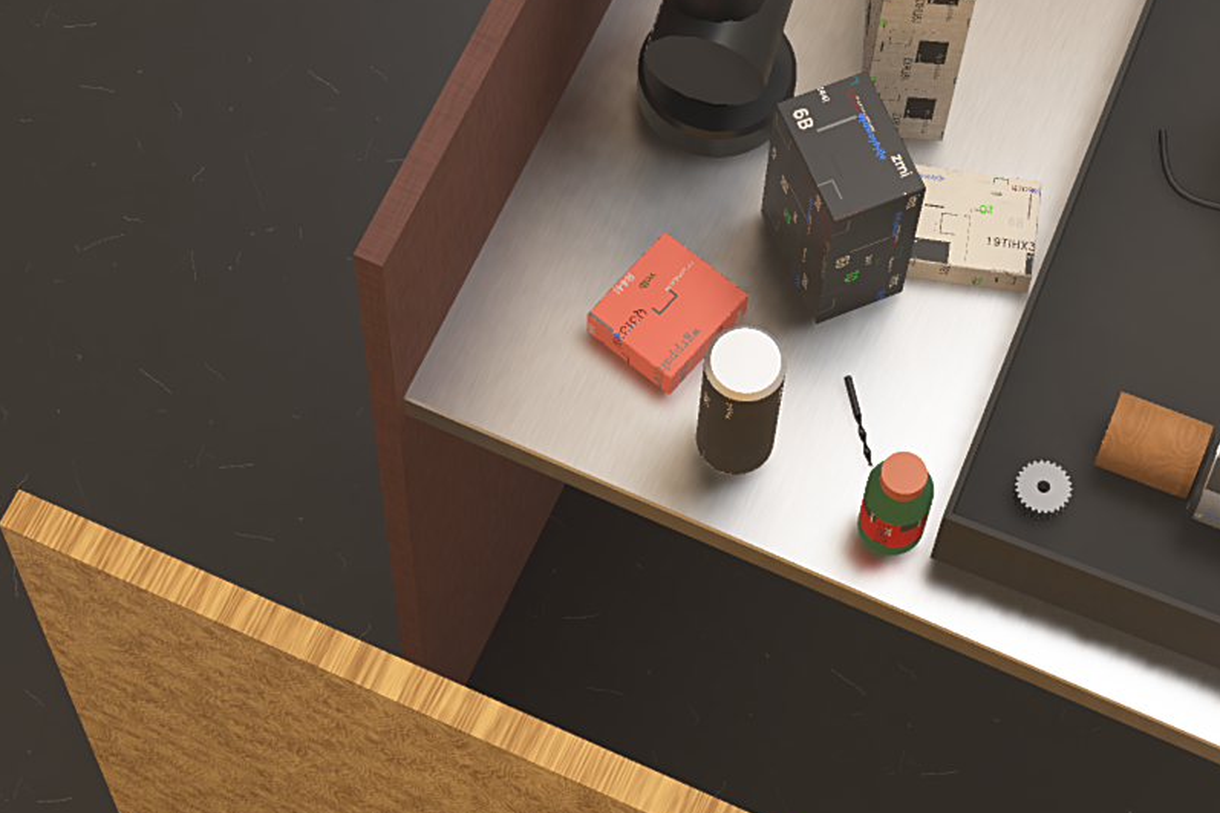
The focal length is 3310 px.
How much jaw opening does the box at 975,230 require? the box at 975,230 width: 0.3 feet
0.3 feet.
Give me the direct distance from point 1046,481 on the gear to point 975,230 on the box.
Approximately 0.7 feet.
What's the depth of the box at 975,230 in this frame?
Approximately 8.4 feet.
